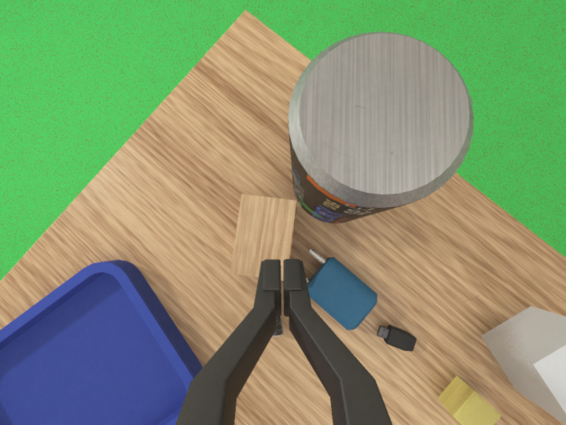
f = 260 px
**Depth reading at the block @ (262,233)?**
17.9 centimeters

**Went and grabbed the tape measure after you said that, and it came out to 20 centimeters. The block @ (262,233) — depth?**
20 centimeters

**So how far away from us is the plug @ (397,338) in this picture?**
21.4 centimeters

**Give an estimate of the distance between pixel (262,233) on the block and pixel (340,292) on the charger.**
7.7 centimeters

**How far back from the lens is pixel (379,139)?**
10.1 centimeters

